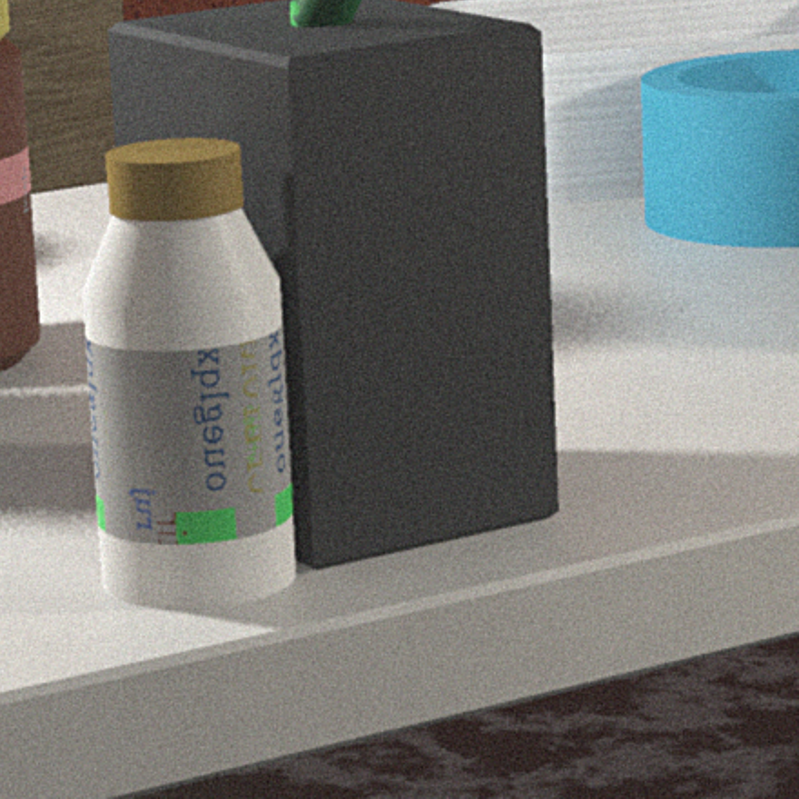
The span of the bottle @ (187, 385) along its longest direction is 10.4 centimetres.
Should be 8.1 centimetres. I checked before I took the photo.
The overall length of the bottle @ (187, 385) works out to 8.1 centimetres.
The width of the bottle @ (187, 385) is 3.4 centimetres.
